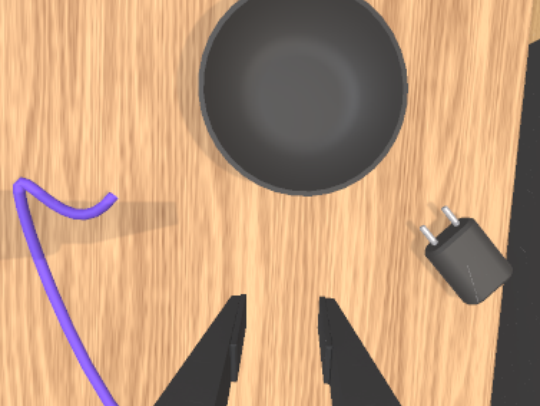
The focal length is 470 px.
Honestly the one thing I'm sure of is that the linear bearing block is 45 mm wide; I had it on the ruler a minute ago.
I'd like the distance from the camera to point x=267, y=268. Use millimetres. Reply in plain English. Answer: Point x=267, y=268 is at a depth of 306 mm.
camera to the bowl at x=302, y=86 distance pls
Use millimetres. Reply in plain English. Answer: The camera sees the bowl at x=302, y=86 at a depth of 297 mm.
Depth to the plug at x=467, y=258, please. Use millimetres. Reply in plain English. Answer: In camera coordinates, the plug at x=467, y=258 has a depth of 290 mm.
